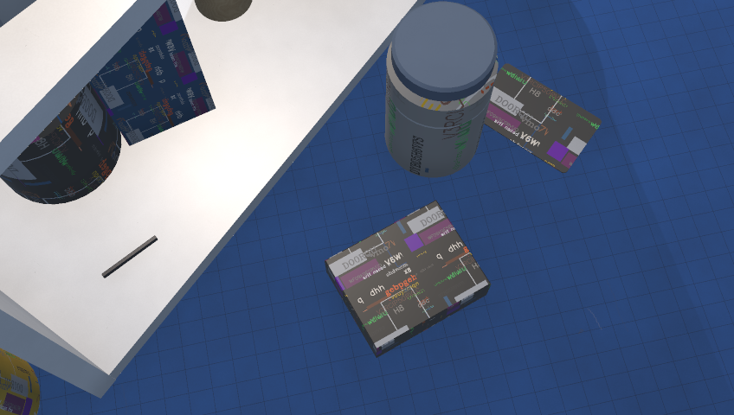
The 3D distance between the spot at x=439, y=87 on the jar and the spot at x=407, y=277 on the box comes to 13.3 cm.
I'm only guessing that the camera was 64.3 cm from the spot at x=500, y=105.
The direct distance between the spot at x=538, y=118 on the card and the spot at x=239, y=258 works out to 24.4 cm.
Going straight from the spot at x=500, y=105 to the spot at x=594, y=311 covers 16.9 cm.
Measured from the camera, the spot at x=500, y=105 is 63.6 cm away.
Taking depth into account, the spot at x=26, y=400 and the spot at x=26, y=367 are 2.6 cm apart.
